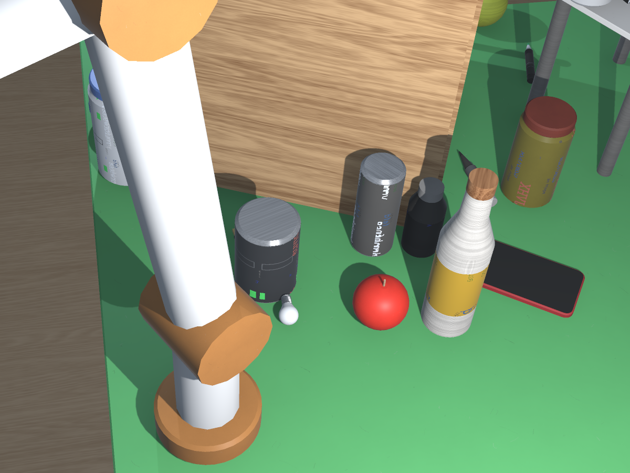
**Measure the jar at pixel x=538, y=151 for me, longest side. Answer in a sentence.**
It's about 15 cm long.

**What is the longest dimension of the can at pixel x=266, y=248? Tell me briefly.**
around 13 cm

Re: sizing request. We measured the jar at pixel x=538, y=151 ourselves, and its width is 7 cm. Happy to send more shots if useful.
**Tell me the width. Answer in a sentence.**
That's given as 7 cm.

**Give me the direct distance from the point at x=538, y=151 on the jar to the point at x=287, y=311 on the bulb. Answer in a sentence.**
I get 39 cm.

